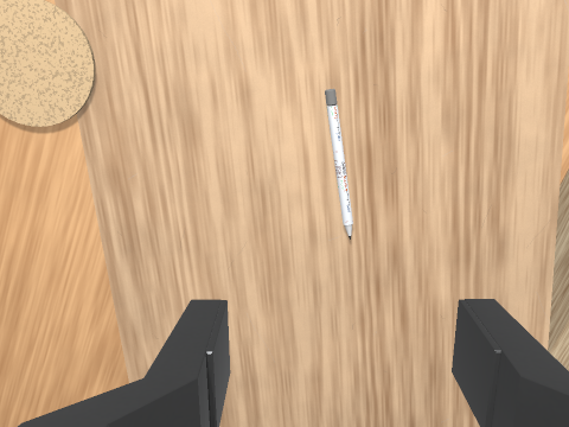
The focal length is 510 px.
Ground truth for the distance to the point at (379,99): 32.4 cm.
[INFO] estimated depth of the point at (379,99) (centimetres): 32.4
